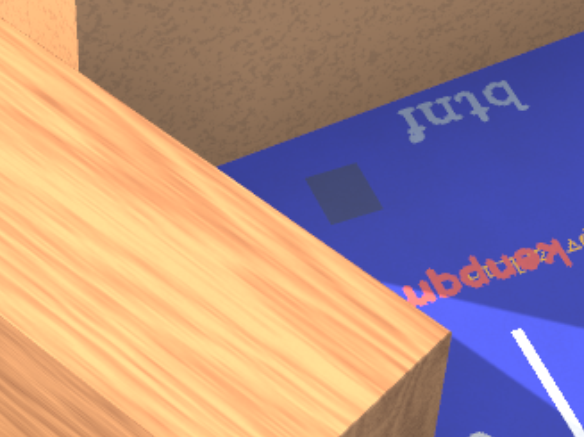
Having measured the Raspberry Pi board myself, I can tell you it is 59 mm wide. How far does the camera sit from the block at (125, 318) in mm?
410 mm
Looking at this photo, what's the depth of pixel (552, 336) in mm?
474 mm
